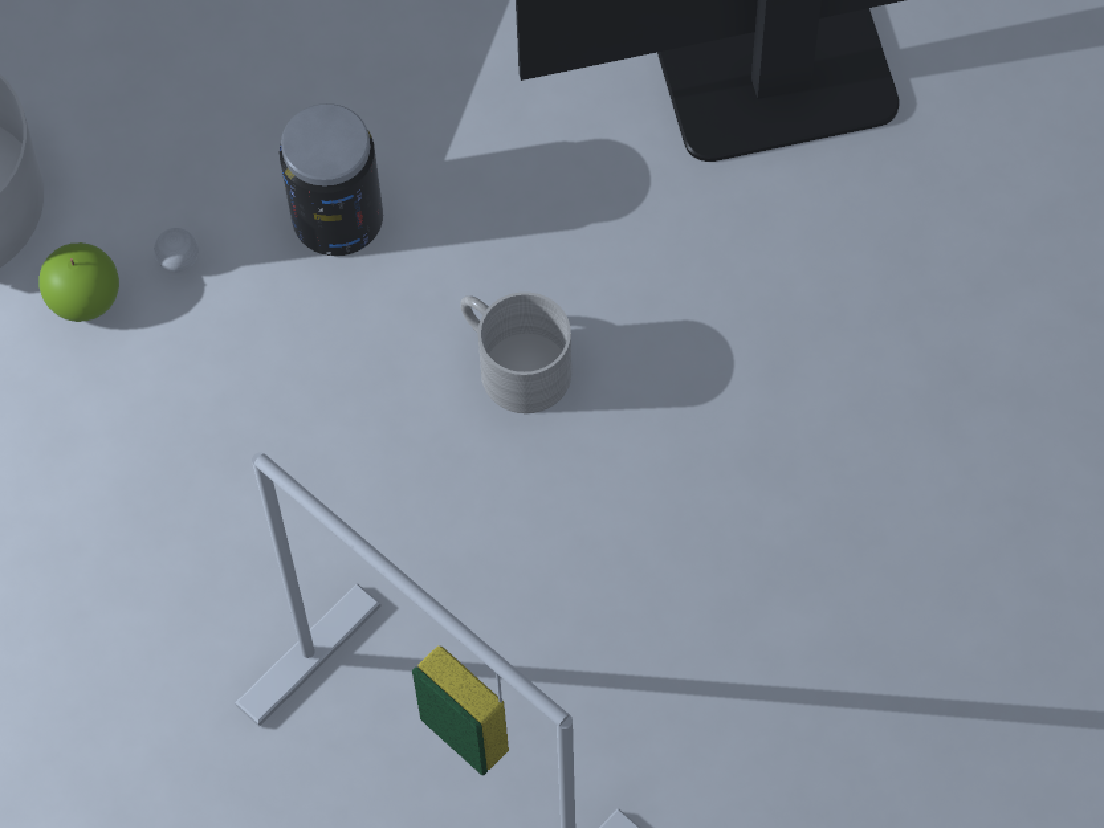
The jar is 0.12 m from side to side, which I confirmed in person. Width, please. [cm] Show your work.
Real span = 12.0 cm (from the question)
There's nothing to calculate: the width is 12.0 cm.
